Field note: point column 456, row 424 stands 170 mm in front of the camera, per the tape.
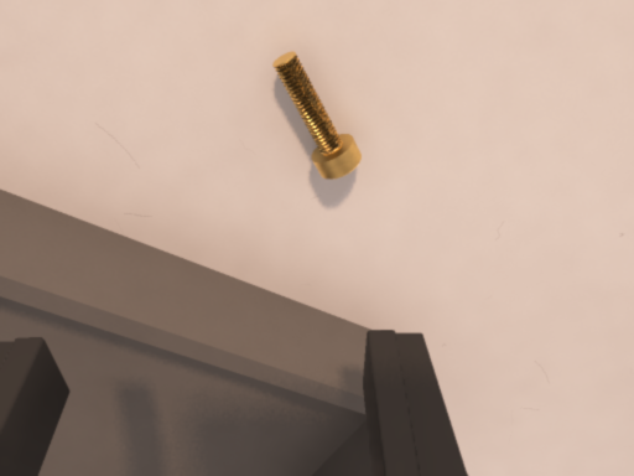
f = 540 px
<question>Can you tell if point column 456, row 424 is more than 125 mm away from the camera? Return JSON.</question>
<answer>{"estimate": true}</answer>
